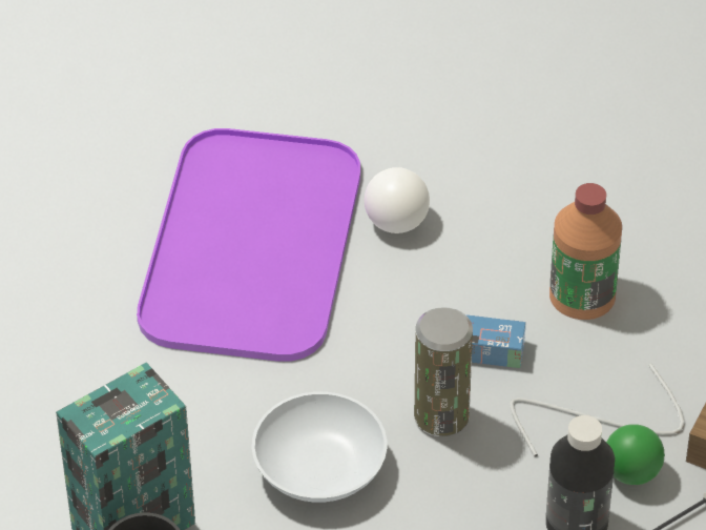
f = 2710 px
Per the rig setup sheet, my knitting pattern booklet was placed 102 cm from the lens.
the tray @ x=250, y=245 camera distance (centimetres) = 275
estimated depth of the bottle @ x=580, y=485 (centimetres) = 243
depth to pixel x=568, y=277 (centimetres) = 265
